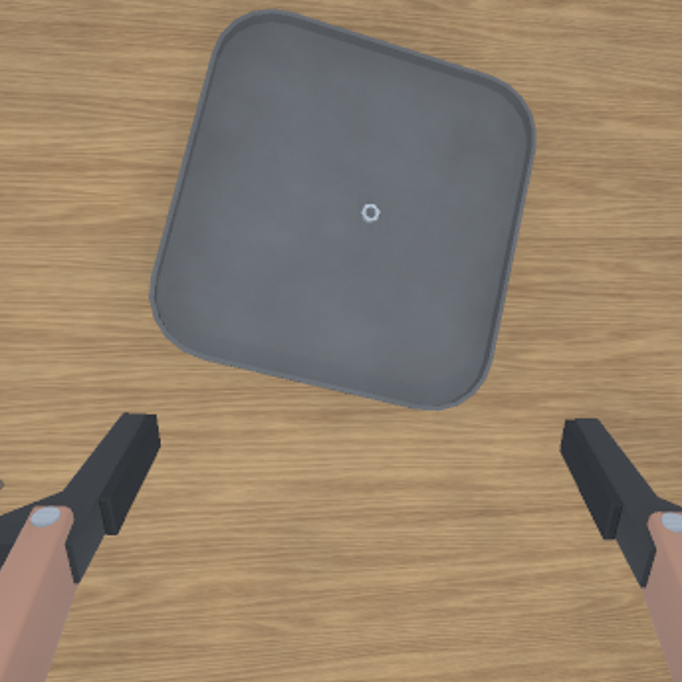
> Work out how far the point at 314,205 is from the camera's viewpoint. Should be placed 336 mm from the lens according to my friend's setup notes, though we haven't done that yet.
366 mm.
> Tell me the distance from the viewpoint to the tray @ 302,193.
366 mm.
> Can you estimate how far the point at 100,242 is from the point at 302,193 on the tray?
116 mm.
